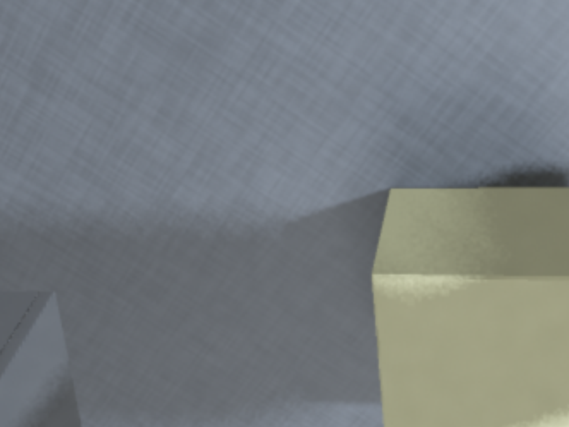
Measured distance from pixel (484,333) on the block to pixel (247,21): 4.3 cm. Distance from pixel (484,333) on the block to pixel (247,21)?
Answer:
4.3 cm.
